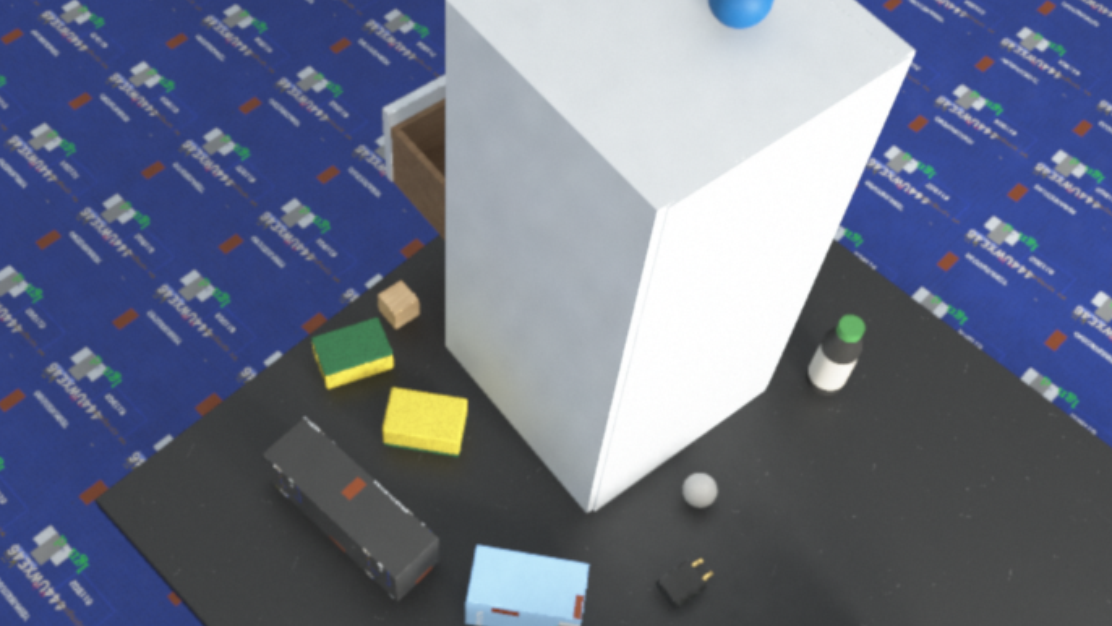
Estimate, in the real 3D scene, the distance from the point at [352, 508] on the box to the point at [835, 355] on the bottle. 2 feet
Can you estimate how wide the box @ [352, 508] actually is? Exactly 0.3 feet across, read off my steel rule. 0.3 feet
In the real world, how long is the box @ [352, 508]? 0.8 feet
